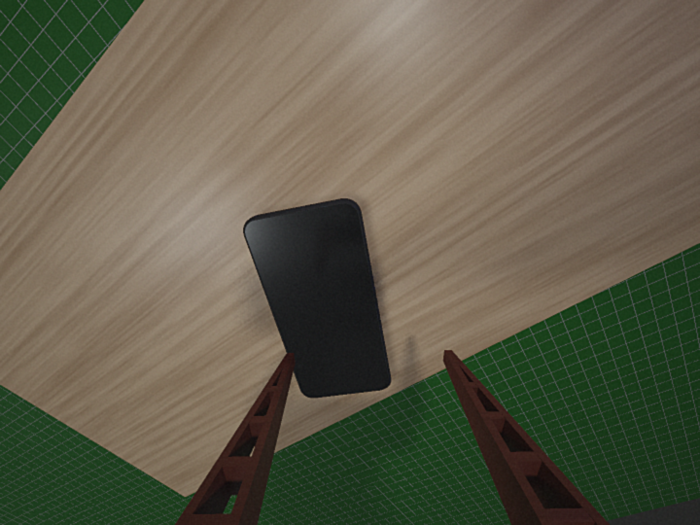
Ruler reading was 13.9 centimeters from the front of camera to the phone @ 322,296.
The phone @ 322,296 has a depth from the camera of 13.9 centimeters.
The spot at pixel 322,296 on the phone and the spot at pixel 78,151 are 12.9 centimeters apart.
